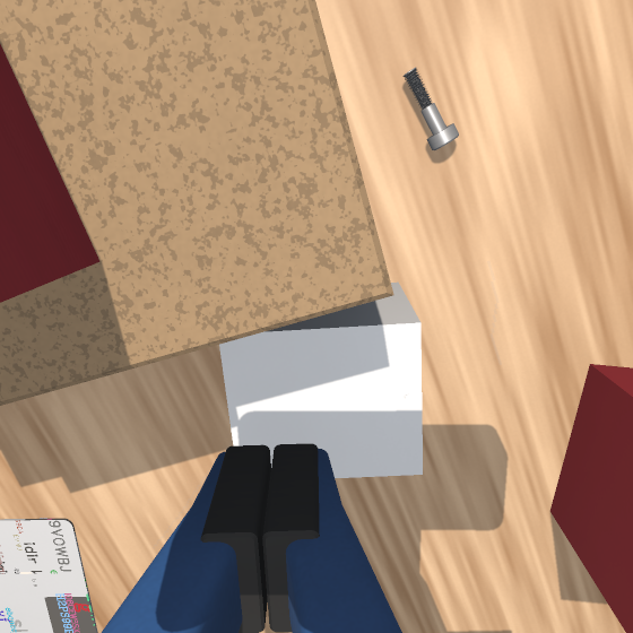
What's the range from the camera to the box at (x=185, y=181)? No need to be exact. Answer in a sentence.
That's 6 cm.
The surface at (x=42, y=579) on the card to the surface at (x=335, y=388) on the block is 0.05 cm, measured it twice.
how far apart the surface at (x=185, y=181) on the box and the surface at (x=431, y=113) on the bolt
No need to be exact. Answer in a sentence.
The distance is about 9 cm.
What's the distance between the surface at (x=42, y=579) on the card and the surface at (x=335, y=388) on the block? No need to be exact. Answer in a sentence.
It looks closer to 15 cm, so I'd double-check that 0.05 cm.
